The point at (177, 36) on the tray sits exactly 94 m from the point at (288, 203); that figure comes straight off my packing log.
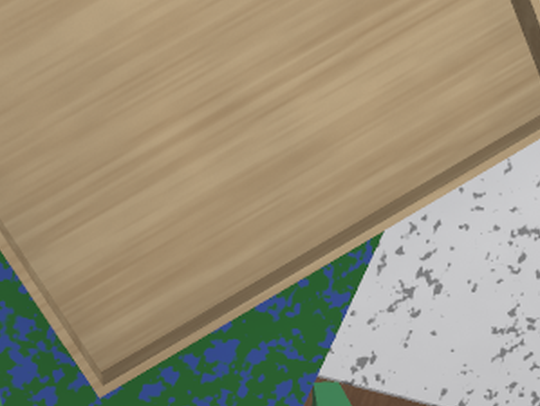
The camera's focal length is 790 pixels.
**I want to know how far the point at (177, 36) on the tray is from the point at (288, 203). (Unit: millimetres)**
That 94 m doesn't fit this picture. I'd estimate 94 millimetres.

